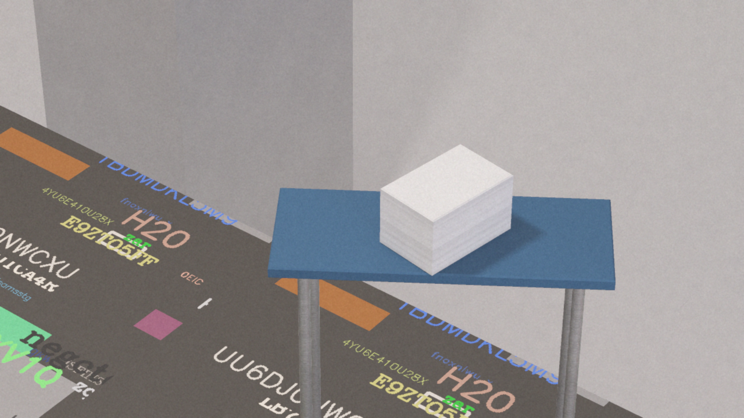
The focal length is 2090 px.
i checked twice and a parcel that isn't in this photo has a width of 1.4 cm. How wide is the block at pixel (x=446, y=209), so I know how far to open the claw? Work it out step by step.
Depth ≈ 123.4 cm
Edges: (421, 166), (472, 251)
Size in the image = √((472 - 421)² + (251 - 166)²) = 99 px
True size = depth × size in the image / focal length = 123.4 × 99 / 2090 = 5.8 cm
